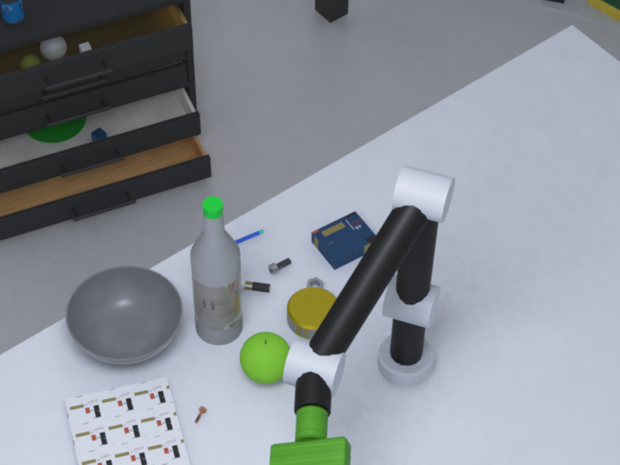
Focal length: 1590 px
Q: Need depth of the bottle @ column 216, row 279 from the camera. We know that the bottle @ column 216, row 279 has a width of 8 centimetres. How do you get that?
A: Actual span: about 8.0 cm, as given
Edge pixels: (191, 272), (240, 268)
Apparent span = sqrt((240 - 191)^2 + (272 - 268)^2) = 49 px
Depth = focal length * actual span / apparent span = 1590 * 8.0 / 49 = 259.6 cm
